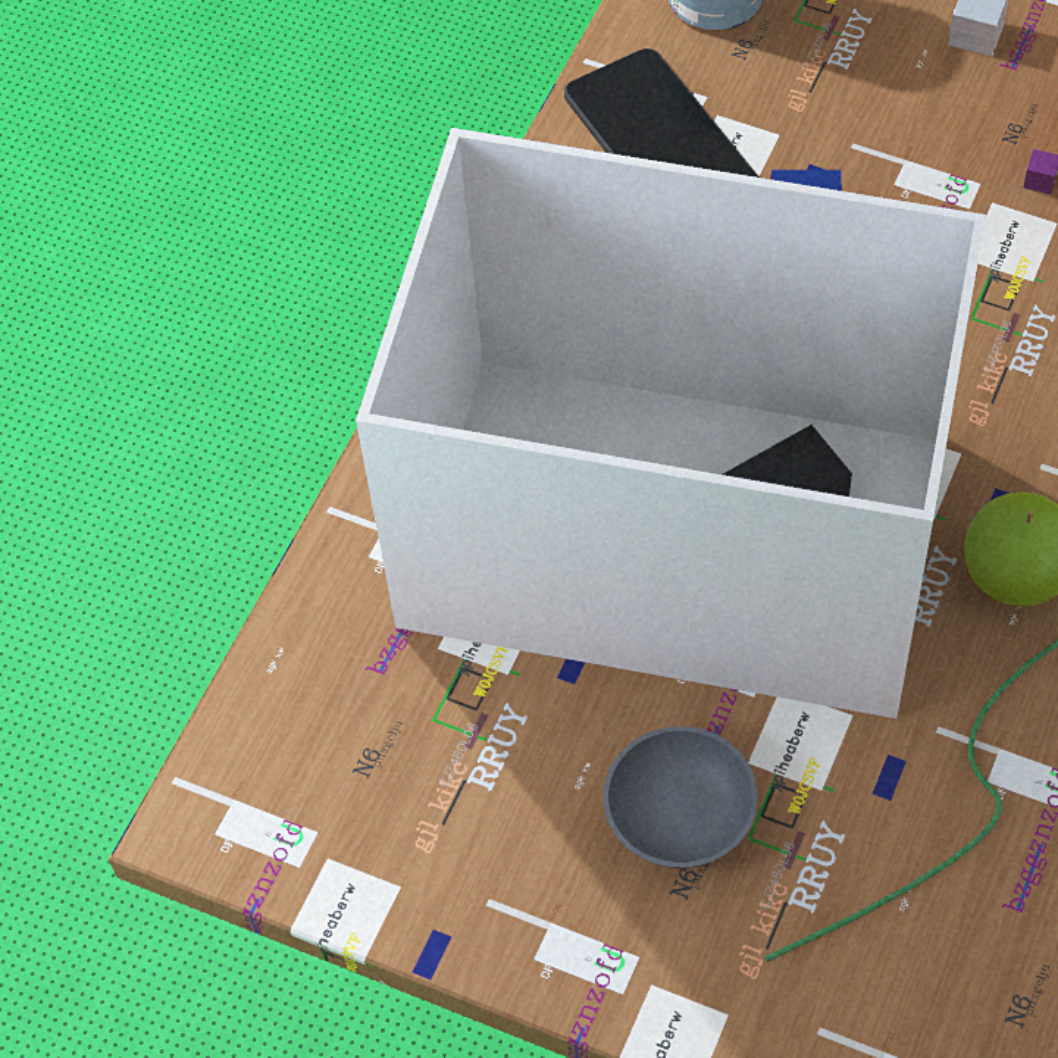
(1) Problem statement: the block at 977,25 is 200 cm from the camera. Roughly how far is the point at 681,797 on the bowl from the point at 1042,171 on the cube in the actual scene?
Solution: 61 cm
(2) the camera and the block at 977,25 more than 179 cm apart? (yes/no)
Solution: yes
